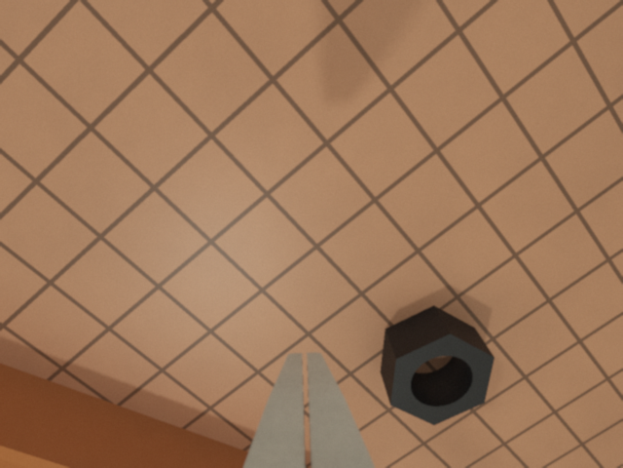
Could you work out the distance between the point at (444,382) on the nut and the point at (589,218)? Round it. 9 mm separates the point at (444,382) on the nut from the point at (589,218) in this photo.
It looks closer to 9 centimetres, so I'd double-check that 9 mm.

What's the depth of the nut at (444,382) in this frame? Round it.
21 centimetres

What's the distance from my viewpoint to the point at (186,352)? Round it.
20 centimetres

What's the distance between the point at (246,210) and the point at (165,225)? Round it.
3 centimetres

